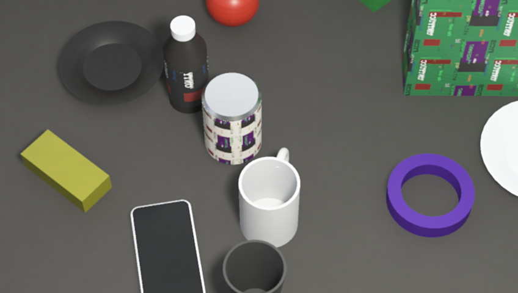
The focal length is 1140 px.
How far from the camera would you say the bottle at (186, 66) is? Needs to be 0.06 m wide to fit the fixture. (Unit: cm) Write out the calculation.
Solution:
Actual size ≈ 5.4 cm
Opposite edges: (165, 66), (207, 63)
Size in the image = √((207 - 165)² + (66 - 63)²) = 42 px
Distance from the camera = focal length × actual size / size in the image = 1140 × 5.4 / 42 = 146.6 cm
